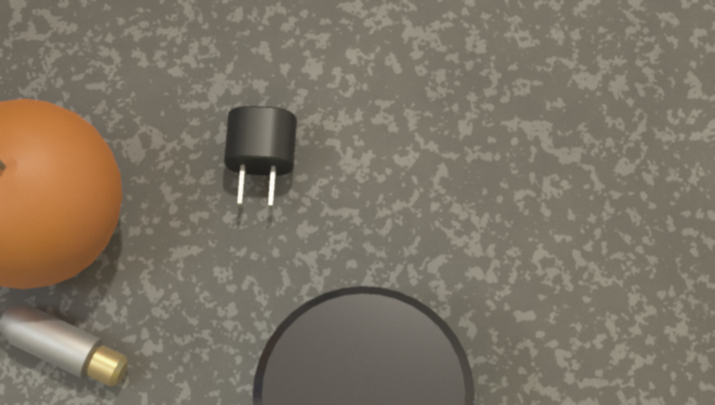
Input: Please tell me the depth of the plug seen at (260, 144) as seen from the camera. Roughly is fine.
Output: Roughly 54 centimeters.
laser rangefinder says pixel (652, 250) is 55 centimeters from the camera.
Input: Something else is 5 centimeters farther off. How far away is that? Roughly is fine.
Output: That comes to 60 centimeters.
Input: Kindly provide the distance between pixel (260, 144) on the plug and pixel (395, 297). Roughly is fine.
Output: 9 centimeters
